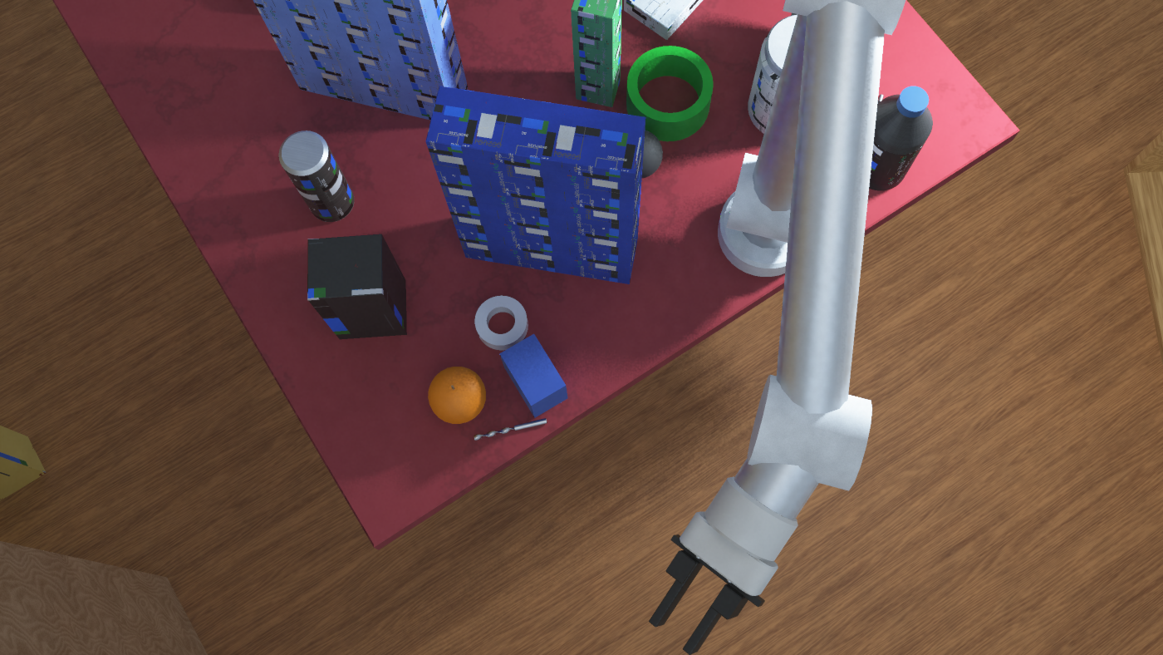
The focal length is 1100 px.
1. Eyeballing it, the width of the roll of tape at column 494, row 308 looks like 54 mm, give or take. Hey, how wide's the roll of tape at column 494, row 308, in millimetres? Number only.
58
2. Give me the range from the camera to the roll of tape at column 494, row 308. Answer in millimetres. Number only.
1237
